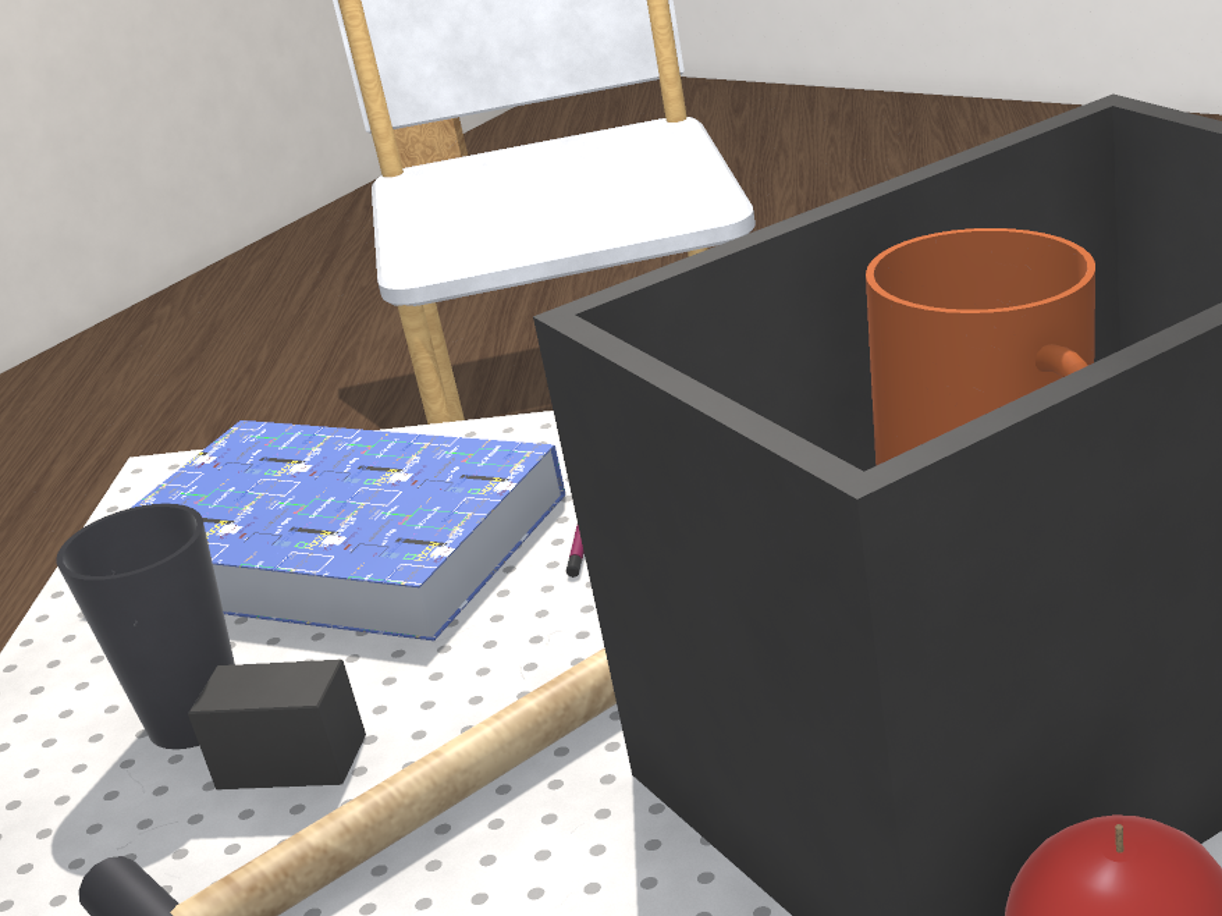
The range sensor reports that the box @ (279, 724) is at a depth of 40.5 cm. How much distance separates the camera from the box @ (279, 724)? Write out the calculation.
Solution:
Distance: about 40.5 cm (your figure)
So the depth is 40.5 cm.
